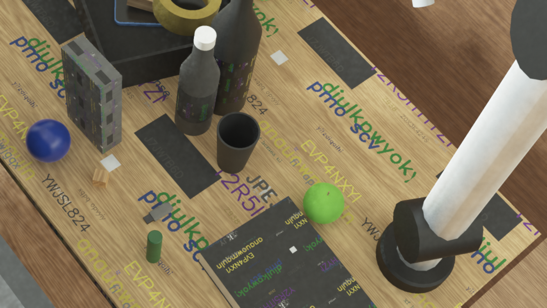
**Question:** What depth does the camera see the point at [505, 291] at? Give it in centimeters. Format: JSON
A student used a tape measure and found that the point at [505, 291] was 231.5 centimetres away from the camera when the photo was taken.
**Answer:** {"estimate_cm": 231.5}

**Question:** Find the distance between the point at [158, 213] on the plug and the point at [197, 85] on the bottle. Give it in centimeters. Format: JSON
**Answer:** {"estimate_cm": 20.3}

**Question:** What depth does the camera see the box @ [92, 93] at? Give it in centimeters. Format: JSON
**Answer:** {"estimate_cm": 119.5}

